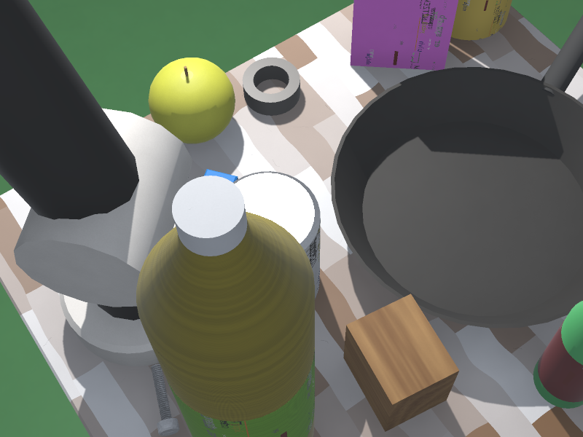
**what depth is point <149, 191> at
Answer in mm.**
524 millimetres

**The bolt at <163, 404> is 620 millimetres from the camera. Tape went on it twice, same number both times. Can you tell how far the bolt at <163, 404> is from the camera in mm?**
620 millimetres

